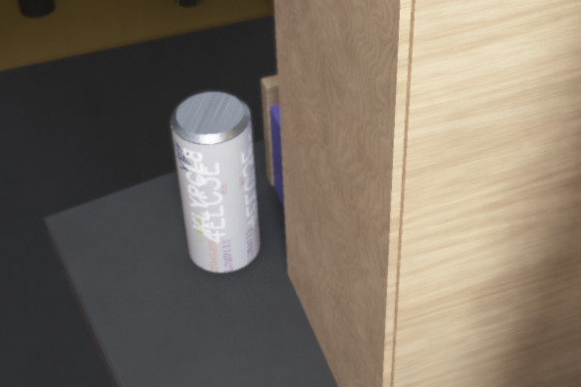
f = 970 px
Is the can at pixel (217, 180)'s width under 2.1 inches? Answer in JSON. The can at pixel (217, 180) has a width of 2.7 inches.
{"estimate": false}

